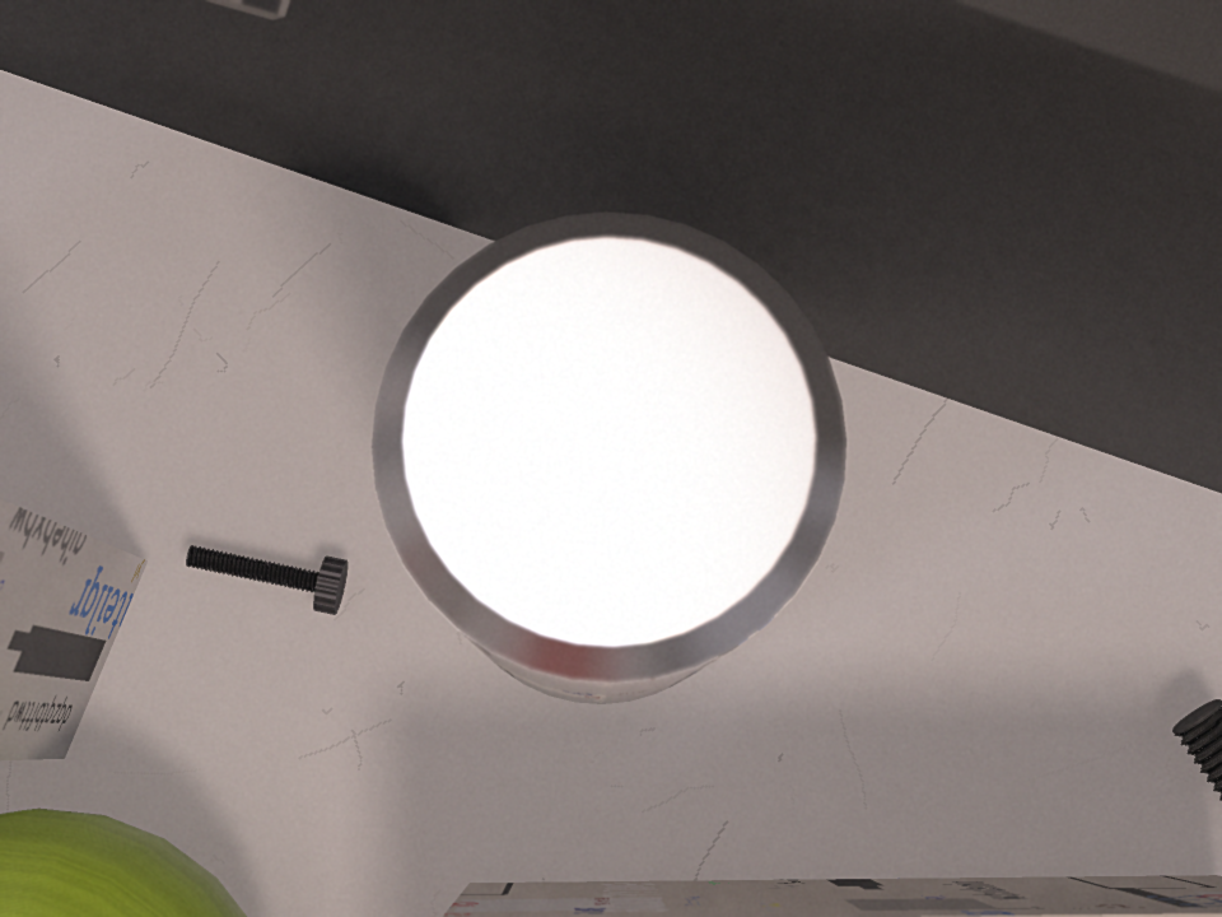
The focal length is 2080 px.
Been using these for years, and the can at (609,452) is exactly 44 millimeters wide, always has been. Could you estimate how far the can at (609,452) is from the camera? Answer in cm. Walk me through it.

True span ~ 4.4 cm (your figure)
Edges: (443, 281), (776, 614)
Span in pixels = sqrt((776 - 443)**2 + (614 - 281)**2) = 471 px
Distance = focal length * true span / span in pixels = 2080 * 4.4 / 471 = 19.4 cm
